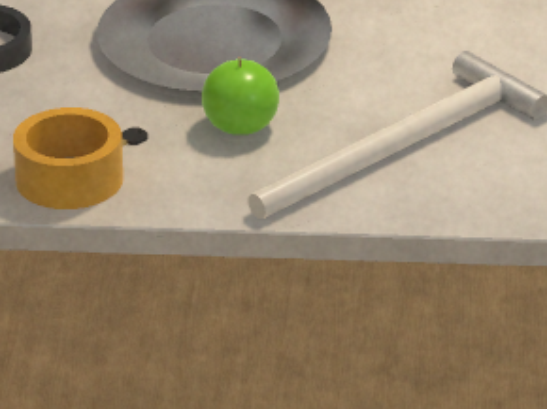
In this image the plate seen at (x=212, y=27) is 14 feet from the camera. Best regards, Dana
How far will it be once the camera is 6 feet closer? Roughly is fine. 8 feet
